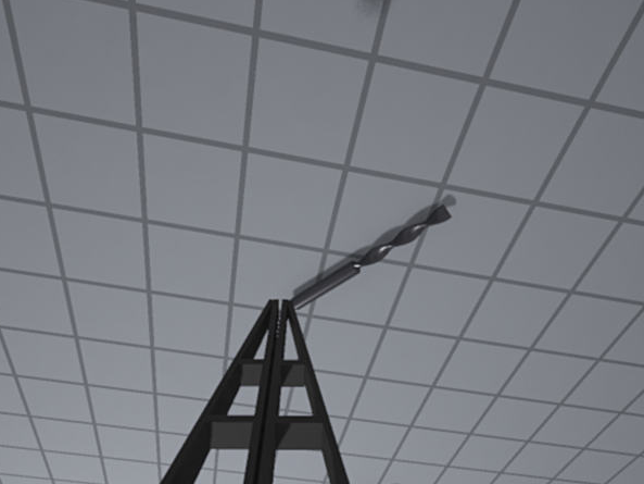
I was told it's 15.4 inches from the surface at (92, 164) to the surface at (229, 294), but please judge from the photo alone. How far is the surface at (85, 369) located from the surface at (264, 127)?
8.3 inches
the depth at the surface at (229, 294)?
8.5 inches
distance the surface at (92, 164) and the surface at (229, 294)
3.8 inches
